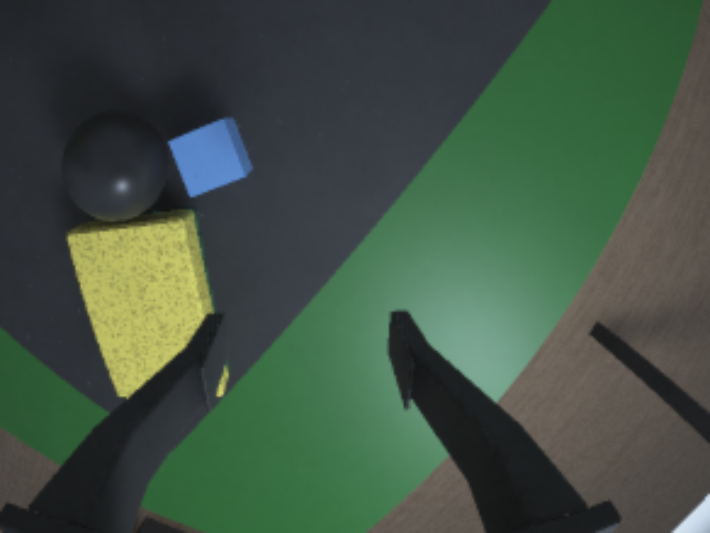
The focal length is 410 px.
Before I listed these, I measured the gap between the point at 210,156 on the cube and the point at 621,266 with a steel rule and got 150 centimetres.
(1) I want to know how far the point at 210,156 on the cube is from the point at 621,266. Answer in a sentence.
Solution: It comes to 150 centimetres.
